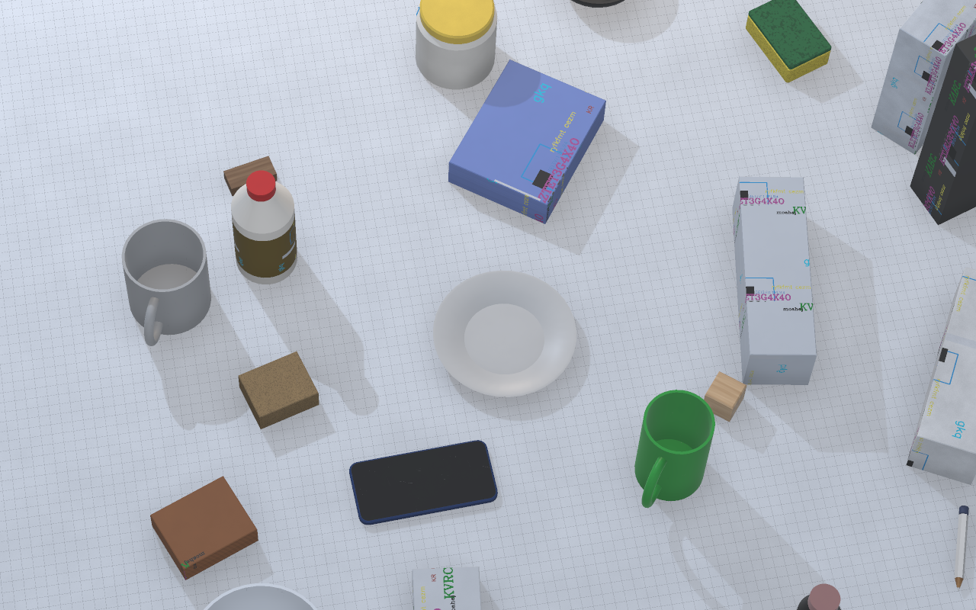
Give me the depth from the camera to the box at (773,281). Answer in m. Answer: The camera is 2.89 m from the box at (773,281).
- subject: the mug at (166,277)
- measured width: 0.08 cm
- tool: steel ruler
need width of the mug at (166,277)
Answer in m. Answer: I think there's been a mix-up: it looks like 0.08 m, not 0.08 cm.
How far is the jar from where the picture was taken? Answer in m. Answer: Maybe 2.99 m.
